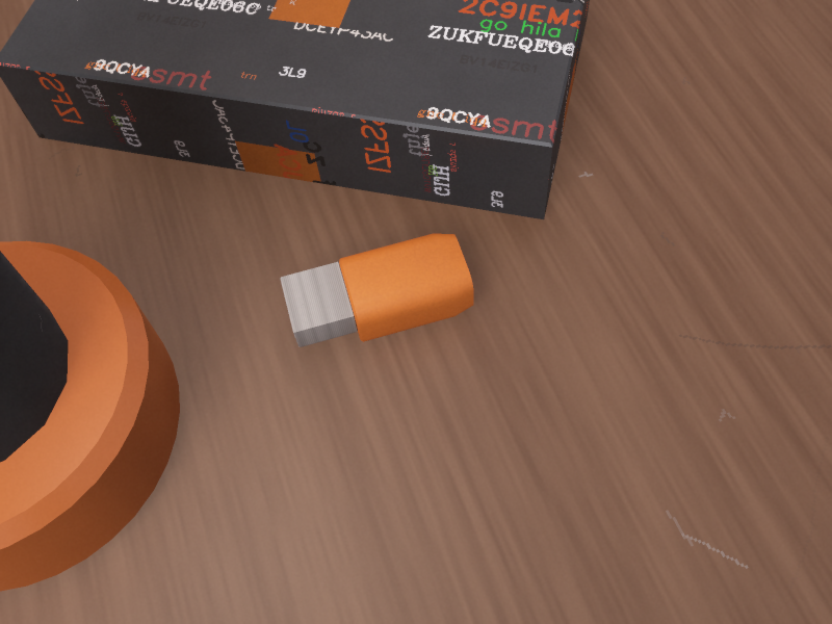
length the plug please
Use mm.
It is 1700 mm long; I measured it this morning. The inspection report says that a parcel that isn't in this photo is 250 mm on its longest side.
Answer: Roughly 52 mm. The 1700 mm figure must have the wrong number or unit.
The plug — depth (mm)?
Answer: 241 mm
